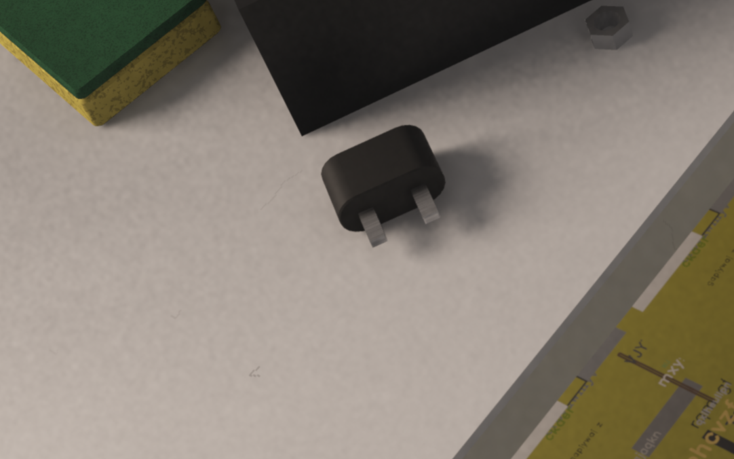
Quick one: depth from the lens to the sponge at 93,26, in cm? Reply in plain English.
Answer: The depth is 79.5 cm.
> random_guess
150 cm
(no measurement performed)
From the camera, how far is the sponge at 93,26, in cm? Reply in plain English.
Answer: 79.5 cm from the camera.
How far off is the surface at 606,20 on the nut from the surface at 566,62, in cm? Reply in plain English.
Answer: ~2.4 cm
